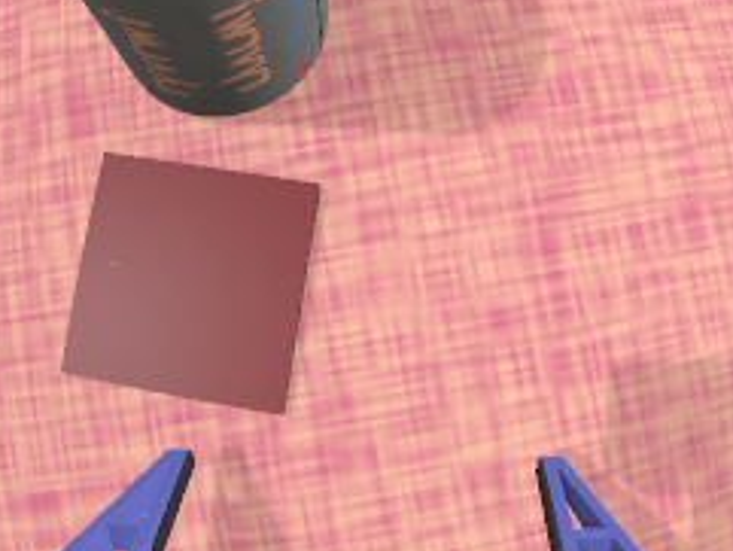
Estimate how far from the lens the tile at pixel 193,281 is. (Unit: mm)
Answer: 172 millimetres.
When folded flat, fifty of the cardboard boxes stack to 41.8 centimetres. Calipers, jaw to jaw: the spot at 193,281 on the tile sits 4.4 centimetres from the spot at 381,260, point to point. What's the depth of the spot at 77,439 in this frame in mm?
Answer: 170 millimetres.
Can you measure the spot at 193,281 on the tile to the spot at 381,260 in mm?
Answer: 44 millimetres.
